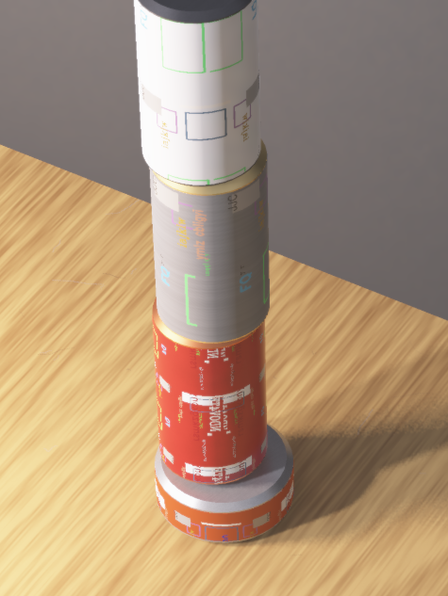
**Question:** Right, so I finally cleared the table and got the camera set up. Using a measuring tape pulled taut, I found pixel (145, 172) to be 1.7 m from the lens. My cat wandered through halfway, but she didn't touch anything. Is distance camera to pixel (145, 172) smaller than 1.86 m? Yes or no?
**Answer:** Yes.

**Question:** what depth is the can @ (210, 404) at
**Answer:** 1.48 m.

